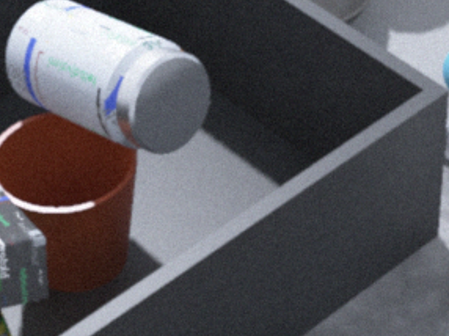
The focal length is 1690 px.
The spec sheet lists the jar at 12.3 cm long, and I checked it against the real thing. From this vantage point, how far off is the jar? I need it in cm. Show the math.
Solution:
Actual size = 12.3 cm (from the question)
Edge pixels: (11, 37), (204, 117)
Size in pixels = √((204 - 11)² + (117 - 37)²) = 209 px
Depth = focal length · actual size / size in pixels = 1690 · 12.3 / 209 = 99.5 cm
